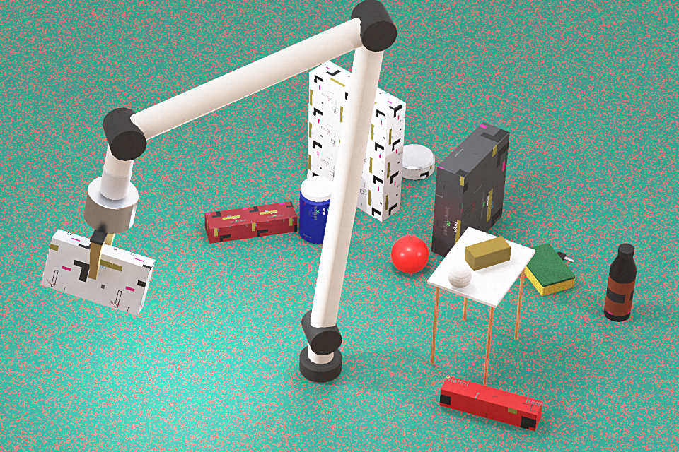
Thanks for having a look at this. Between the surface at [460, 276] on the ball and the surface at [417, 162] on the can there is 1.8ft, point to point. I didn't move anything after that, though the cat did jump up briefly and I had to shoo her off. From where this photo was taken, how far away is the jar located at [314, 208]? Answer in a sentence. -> The depth is 11.6ft.
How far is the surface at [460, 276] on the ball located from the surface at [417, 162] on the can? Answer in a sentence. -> I'll go with the given 1.8ft.
